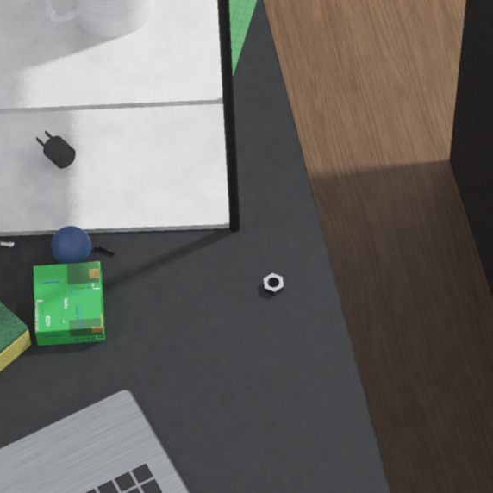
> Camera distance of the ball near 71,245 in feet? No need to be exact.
7 ft.
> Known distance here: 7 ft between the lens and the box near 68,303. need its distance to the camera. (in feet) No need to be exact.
7 ft.
